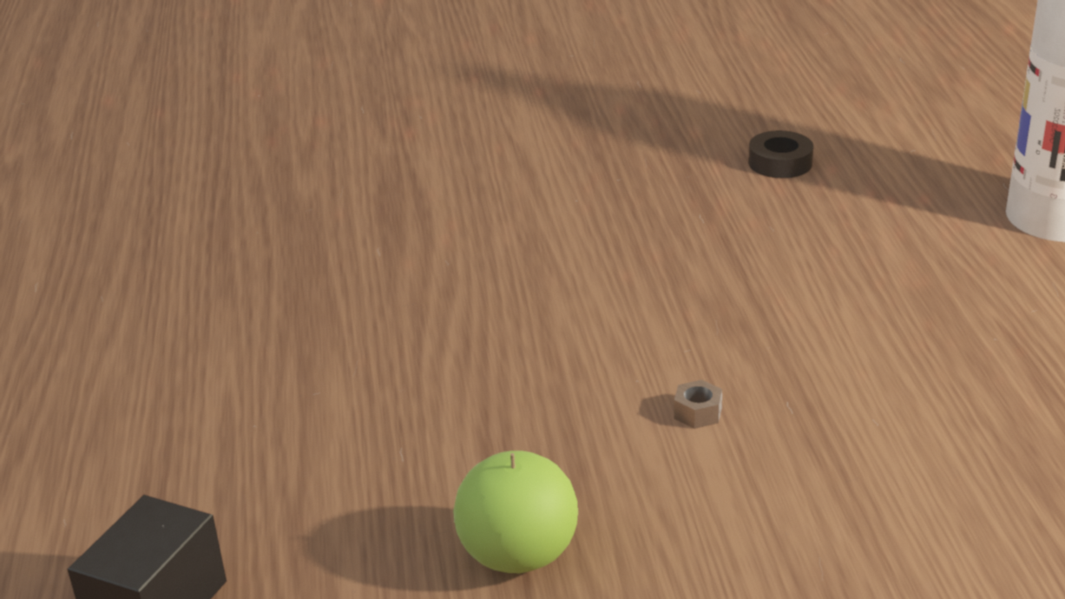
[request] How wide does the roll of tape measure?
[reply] approximately 2.2 inches
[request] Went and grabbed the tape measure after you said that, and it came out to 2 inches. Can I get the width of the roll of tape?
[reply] 2 inches
